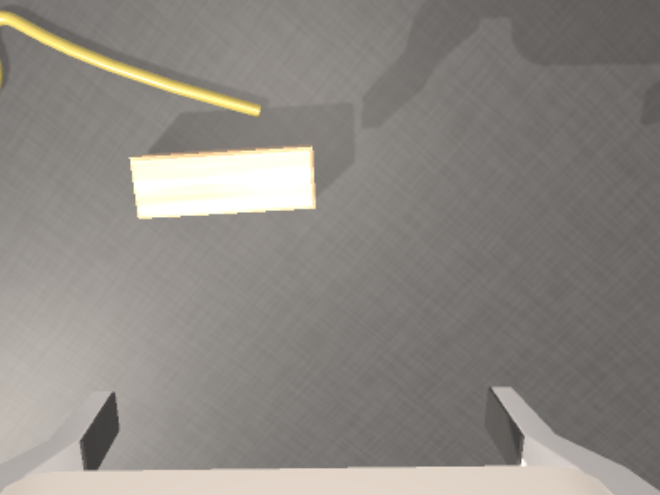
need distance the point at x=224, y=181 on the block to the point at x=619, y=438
23.1 centimetres.
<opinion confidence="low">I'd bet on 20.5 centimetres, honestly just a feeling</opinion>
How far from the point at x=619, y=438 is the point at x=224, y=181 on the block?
23.1 centimetres.
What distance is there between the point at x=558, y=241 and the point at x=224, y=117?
15.6 centimetres.
